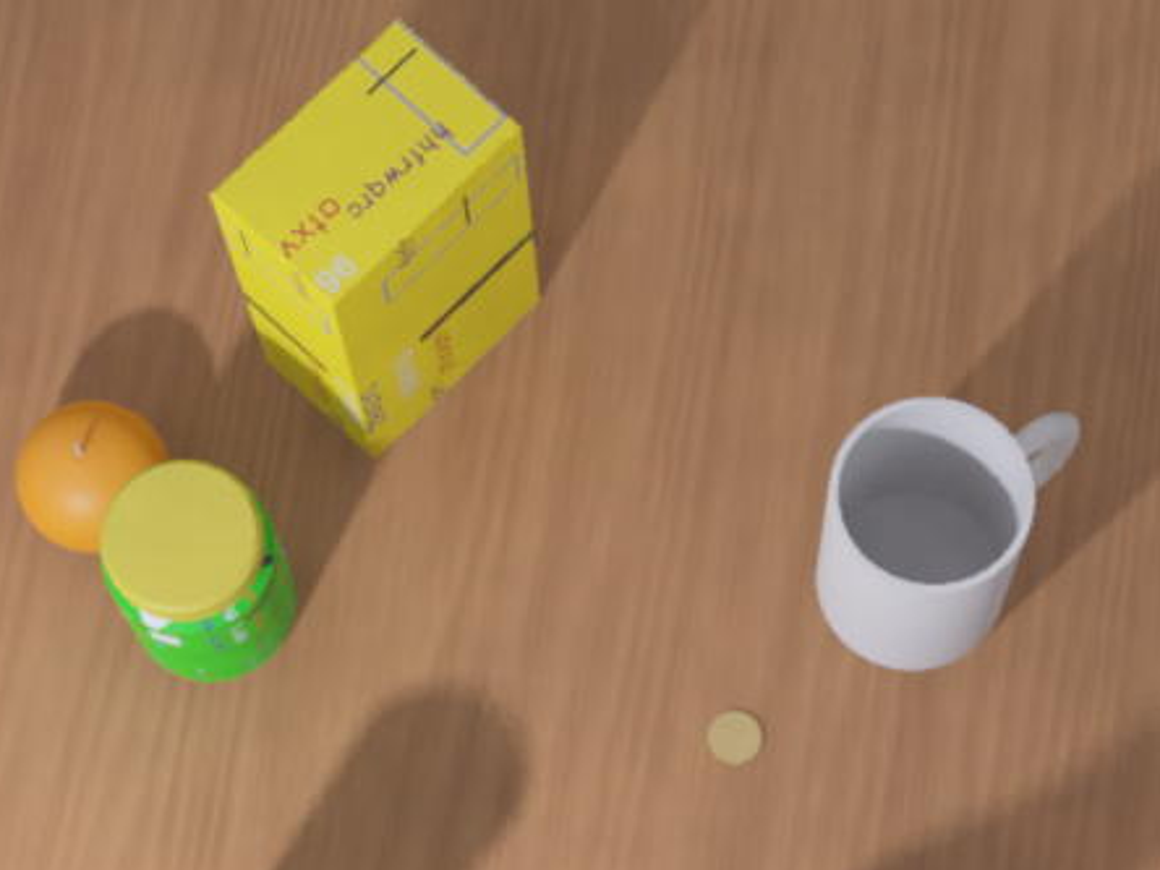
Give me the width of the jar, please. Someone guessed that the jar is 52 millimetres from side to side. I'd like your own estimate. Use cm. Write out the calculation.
Depth ≈ 120.0 cm
Opposite edges: (123, 607), (272, 533)
Size in pixels = √((272 - 123)² + (607 - 533)²) = 166 px
Focal length ≈ 3230 px
Actual size = depth · size in pixels / focal length = 120.0 · 166 / 3230 = 6.2 cm
